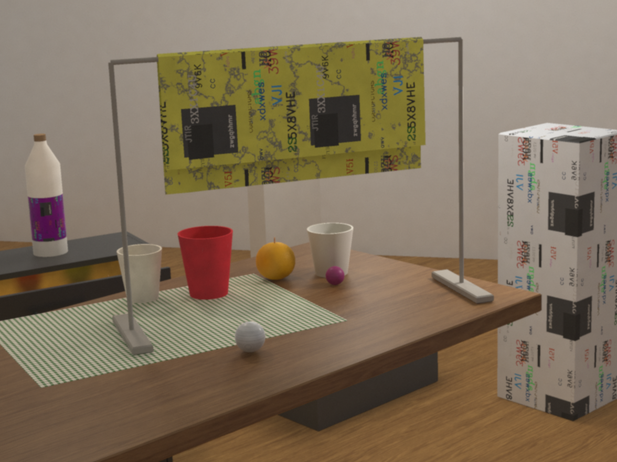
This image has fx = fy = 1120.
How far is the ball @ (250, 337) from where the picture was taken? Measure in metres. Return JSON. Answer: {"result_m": 1.54}
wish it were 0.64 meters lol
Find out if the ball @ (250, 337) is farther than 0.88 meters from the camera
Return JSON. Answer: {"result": true}
